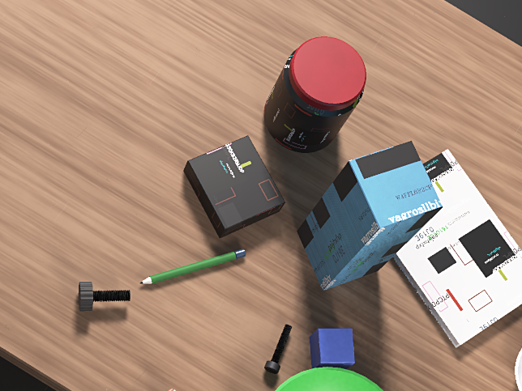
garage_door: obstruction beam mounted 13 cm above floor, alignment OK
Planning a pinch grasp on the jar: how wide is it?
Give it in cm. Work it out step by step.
Distance from the camera ≈ 122.9 cm
Edge pixels: (281, 72), (348, 117)
Size in pixels = sqrt((348 - 281)^2 + (117 - 72)^2) = 81 px
Focal length ≈ 1210 px
Real size = distance from the camera * size in pixels / focal length = 122.9 * 81 / 1210 = 8.2 cm
